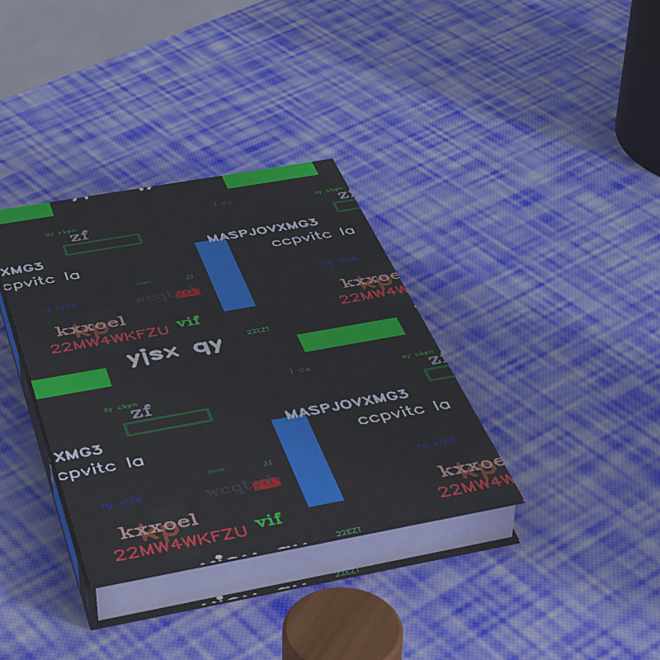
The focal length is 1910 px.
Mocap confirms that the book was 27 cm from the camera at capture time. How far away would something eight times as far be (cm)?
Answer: Going by the figure you gave, it's 216 cm.
